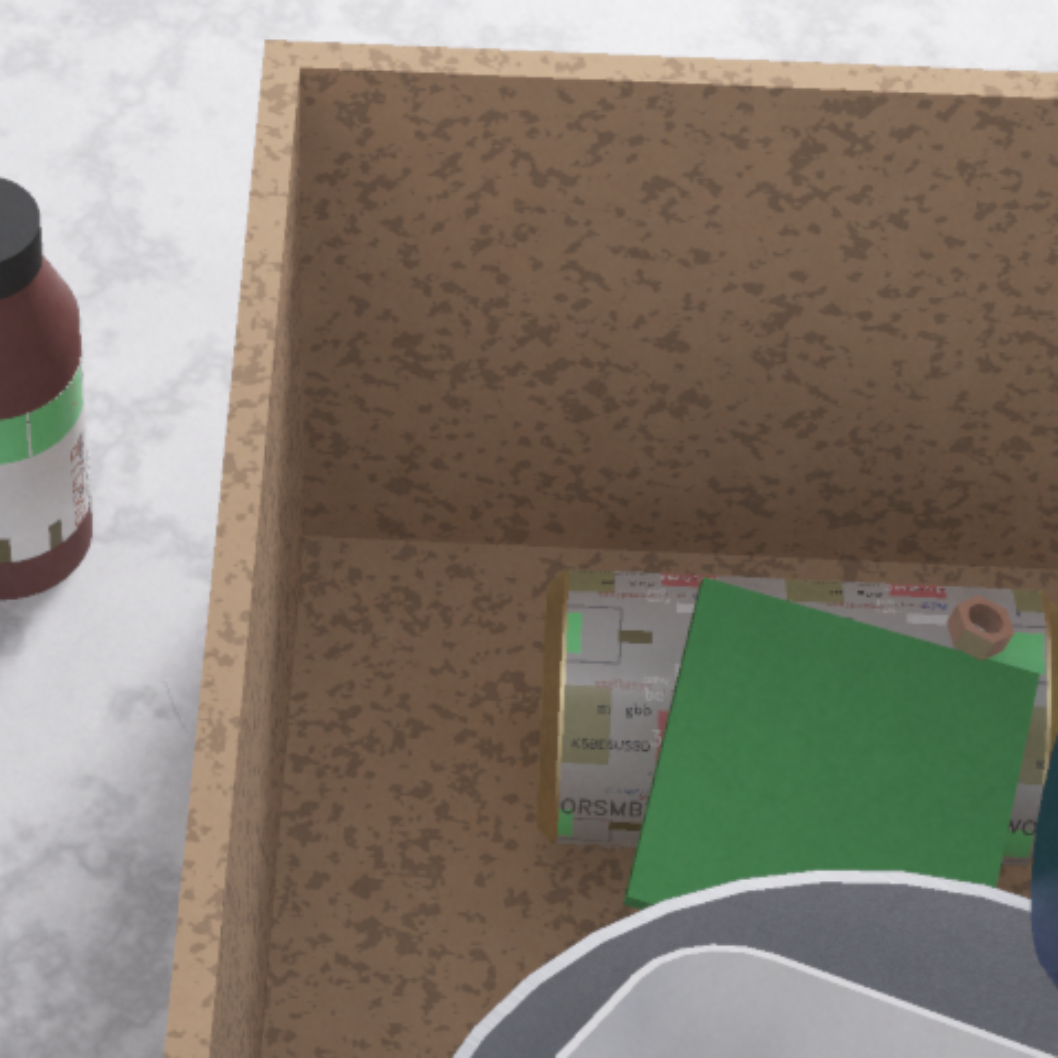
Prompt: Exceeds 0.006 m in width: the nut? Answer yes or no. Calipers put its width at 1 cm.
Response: Yes.

